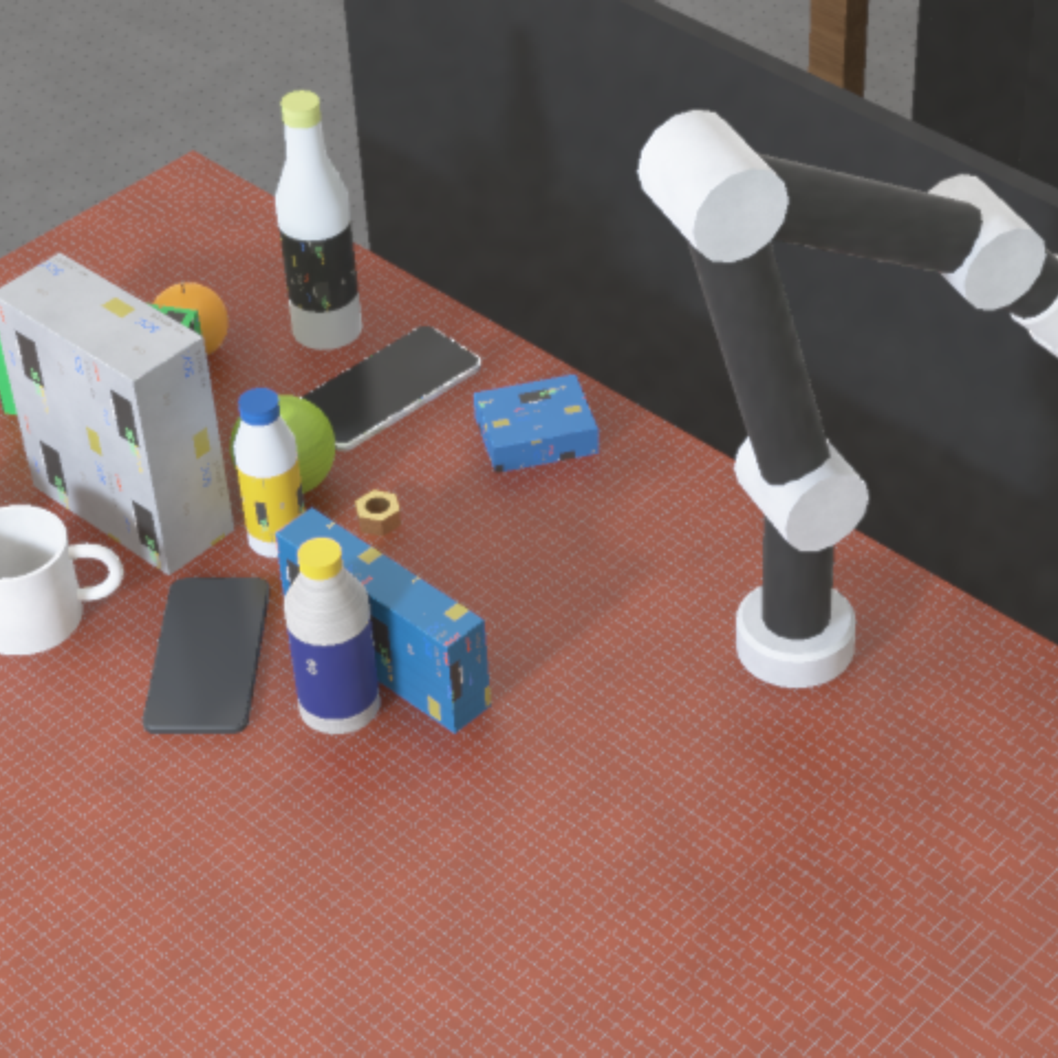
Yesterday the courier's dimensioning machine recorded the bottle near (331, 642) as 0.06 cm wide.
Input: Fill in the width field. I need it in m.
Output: I think there's been a mix-up: it looks like 0.06 meters, not 0.06 cm.
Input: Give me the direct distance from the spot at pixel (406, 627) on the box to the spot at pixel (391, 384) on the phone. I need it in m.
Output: 0.37 meters
